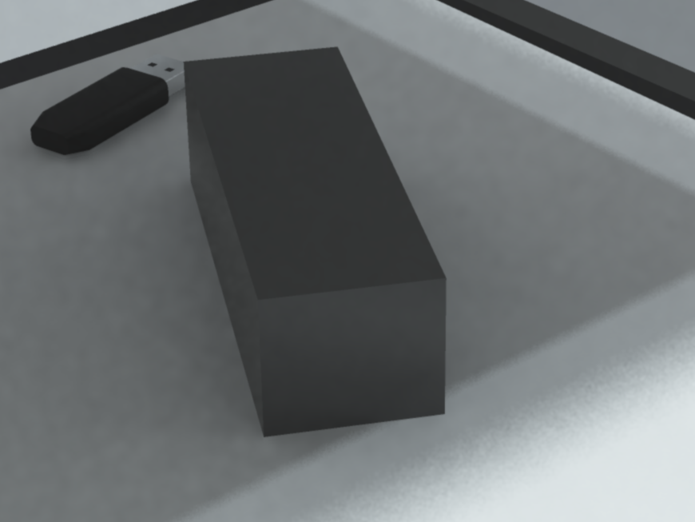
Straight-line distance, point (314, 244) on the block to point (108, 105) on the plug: 118 mm.
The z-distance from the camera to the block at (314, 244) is 383 mm.
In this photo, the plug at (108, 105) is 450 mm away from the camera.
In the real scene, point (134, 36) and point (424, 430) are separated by 734 mm, point to point.
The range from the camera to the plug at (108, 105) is 450 mm.
